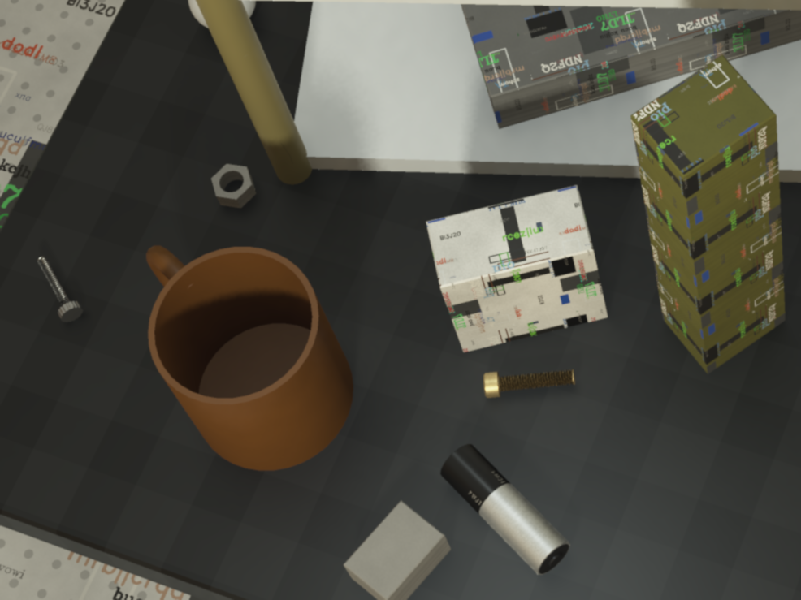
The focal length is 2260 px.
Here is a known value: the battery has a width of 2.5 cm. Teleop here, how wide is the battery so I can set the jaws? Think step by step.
Actual span = 2.5 cm (given)
So the width is 2.5 cm.
